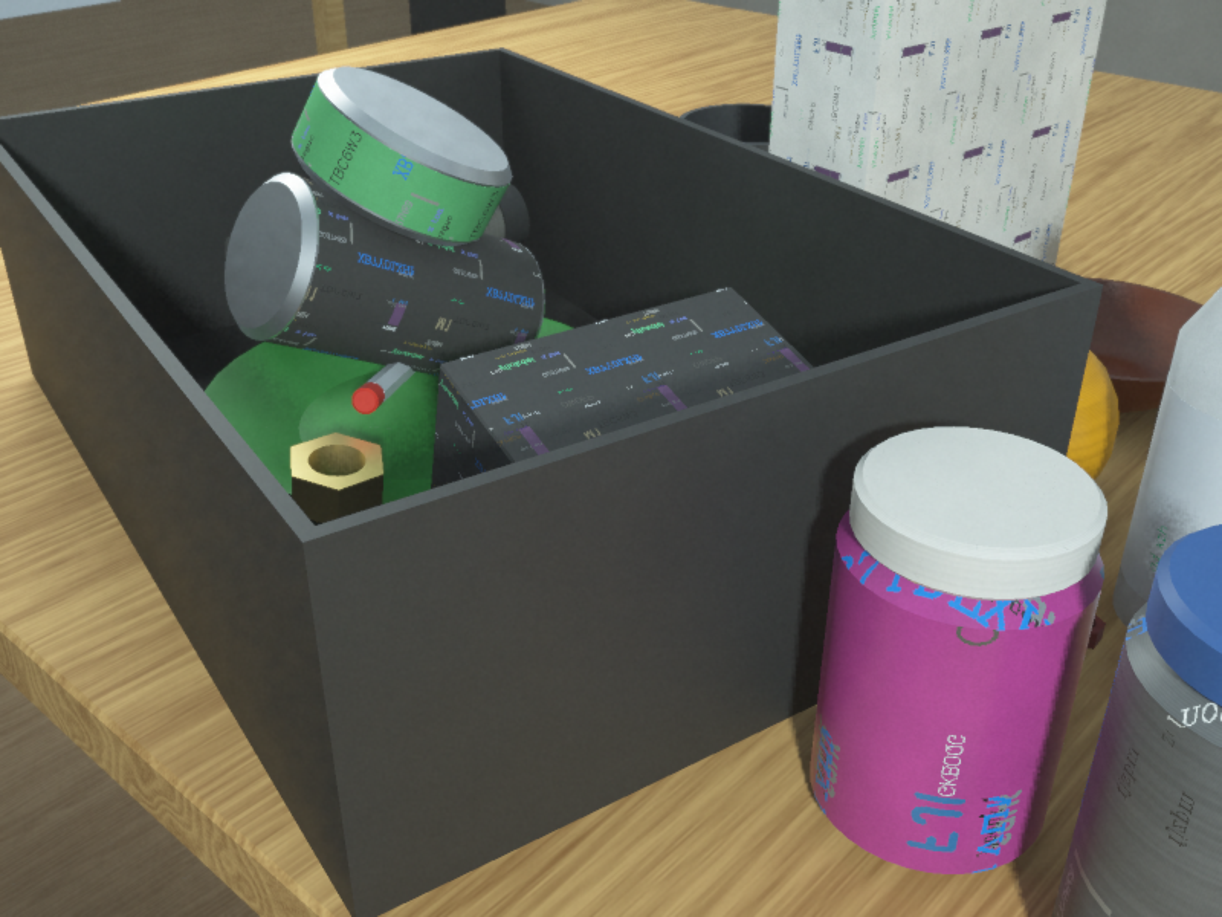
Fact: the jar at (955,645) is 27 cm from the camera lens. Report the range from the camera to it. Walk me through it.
Depth = 27.0 cm (your figure)
Answer: 27.0 cm
